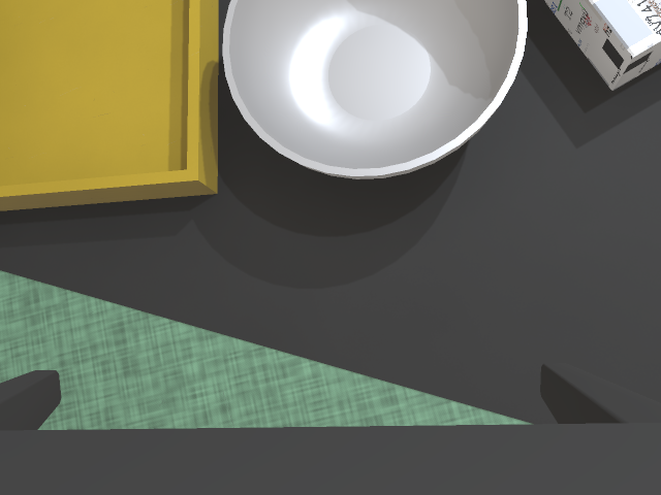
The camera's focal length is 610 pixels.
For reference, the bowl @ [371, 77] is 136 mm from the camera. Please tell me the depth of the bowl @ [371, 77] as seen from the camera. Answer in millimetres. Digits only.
136
